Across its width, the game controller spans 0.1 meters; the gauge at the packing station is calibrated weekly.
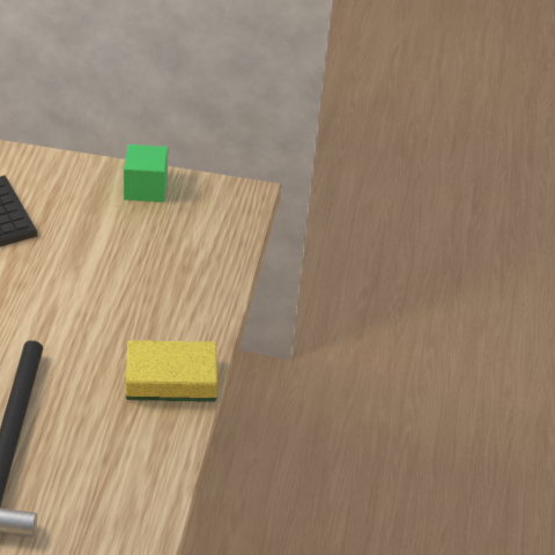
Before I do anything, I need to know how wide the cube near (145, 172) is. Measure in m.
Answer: 0.06 meters, roughly.
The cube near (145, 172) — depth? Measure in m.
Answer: Estimated at 1.91 meters.
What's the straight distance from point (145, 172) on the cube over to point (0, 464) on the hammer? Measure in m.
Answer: ~0.52 meters
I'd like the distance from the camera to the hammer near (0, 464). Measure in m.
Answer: The depth is 1.58 meters.
